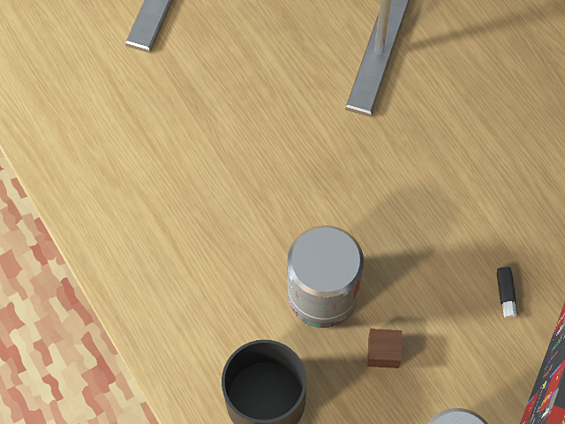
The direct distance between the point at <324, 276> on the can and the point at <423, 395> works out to 17 cm.
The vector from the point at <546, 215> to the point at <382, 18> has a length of 28 cm.
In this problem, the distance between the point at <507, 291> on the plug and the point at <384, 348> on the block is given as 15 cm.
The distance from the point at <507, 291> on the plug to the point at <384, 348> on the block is 15 cm.
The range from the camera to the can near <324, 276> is 109 cm.
